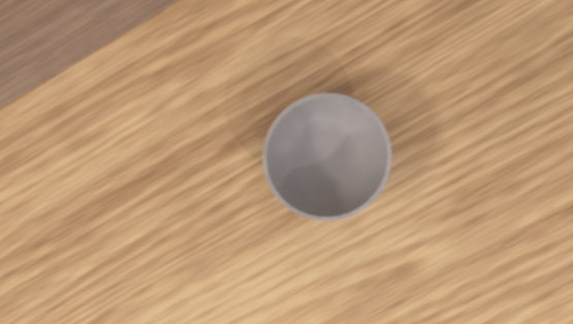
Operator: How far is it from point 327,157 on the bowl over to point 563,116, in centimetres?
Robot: Straight line: 18.5 cm.
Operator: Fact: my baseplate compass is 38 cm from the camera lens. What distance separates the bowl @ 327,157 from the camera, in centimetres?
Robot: Its depth is about 37 cm.
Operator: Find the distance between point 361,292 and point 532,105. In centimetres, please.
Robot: Around 19.8 cm, point to point.
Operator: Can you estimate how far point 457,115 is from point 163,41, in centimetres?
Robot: Close to 23.5 cm.
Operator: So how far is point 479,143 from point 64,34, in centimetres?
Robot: Straight line: 68.1 cm.
